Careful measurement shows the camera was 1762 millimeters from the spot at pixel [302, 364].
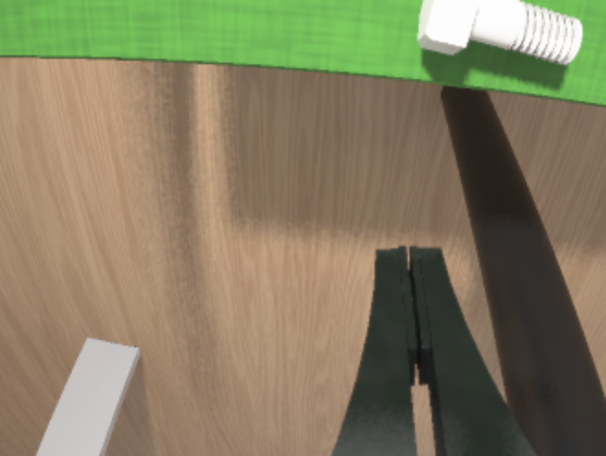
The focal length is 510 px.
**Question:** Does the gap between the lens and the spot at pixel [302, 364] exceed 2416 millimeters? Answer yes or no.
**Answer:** No

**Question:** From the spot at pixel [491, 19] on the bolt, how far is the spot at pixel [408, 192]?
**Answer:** 1117 millimeters

